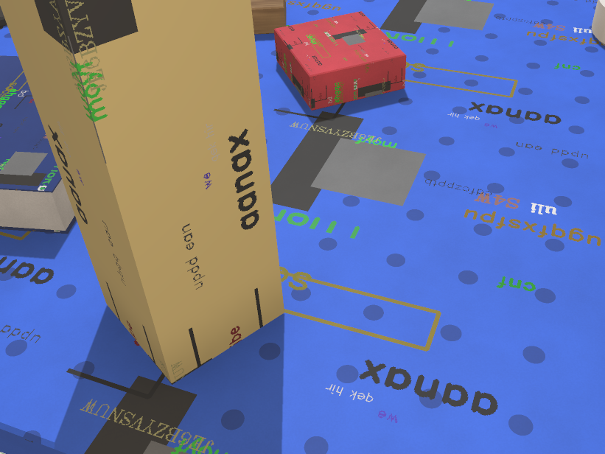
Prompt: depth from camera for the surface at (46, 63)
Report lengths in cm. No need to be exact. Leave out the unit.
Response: 25

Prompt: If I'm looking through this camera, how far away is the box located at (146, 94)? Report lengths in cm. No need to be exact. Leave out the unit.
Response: 24

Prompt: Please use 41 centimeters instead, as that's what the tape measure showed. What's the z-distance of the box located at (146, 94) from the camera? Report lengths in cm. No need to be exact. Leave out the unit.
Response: 41

